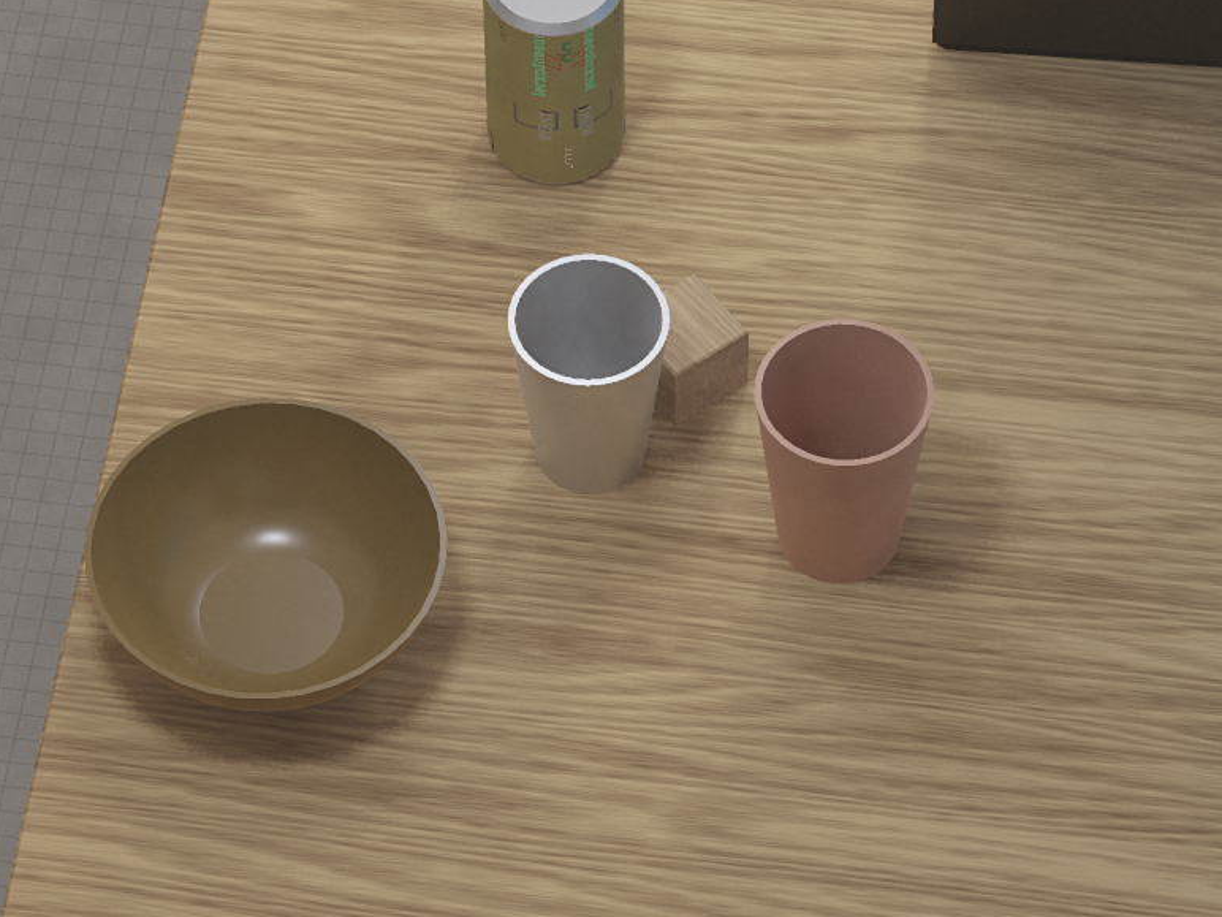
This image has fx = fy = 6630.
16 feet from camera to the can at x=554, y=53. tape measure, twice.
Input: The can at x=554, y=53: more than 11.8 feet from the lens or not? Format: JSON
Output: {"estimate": true}
